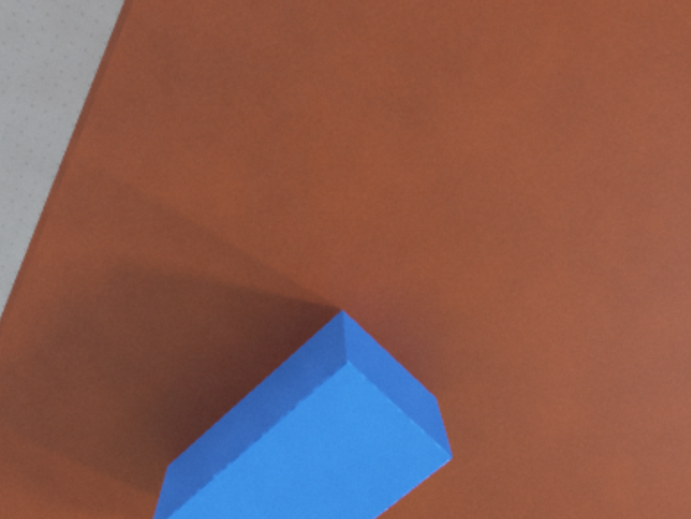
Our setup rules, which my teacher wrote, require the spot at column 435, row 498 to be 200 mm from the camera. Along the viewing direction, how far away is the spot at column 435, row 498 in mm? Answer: 199
